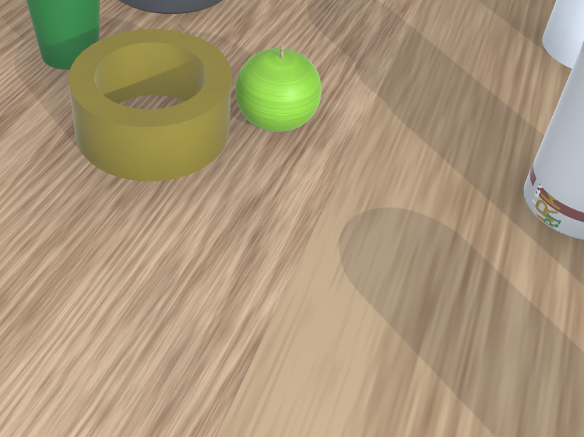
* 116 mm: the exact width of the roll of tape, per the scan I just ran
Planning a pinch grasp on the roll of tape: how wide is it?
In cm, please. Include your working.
Real size ≈ 11.6 cm, as given
Answer: 11.6 cm
